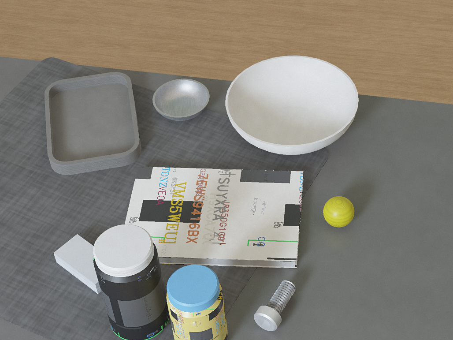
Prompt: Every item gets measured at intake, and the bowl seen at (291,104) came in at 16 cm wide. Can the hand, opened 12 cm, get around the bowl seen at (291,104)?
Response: No.

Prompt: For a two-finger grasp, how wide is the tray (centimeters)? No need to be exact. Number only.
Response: 11

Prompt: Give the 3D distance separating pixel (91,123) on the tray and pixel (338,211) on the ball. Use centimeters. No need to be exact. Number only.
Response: 35

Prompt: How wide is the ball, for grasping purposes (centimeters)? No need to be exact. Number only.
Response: 3

